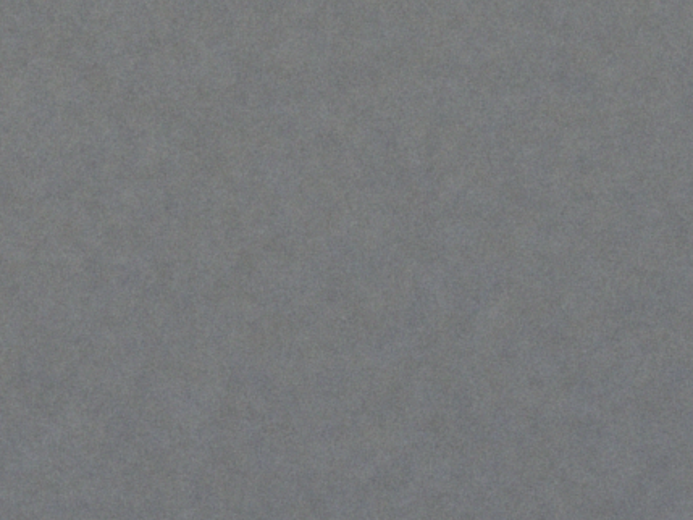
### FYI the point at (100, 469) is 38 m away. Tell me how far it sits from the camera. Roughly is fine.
It looks closer to 38 inches, so I'd double-check that 38 m.

